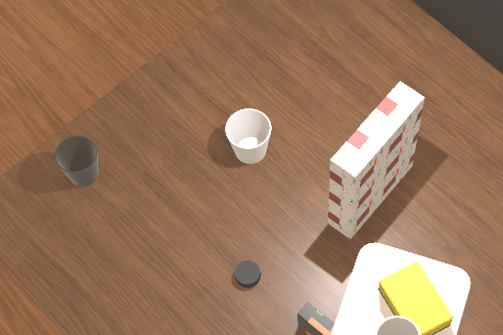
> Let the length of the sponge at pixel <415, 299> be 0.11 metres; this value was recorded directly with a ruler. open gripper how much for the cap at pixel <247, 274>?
0.05 metres wide.
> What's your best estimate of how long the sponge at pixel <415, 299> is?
0.11 metres.
